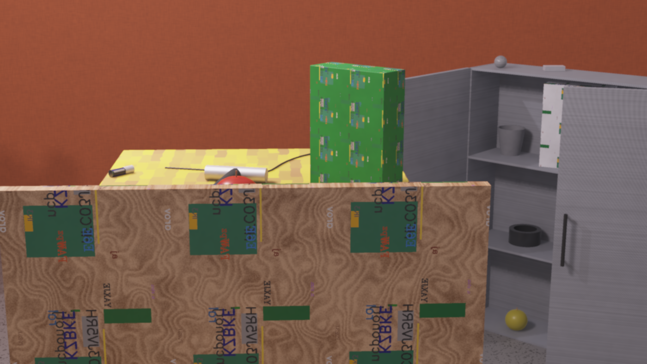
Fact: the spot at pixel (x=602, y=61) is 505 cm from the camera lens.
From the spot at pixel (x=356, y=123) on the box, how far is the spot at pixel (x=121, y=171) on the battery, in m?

0.5 m

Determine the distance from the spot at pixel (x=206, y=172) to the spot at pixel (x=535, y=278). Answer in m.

2.04 m

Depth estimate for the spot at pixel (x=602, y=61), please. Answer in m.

5.05 m

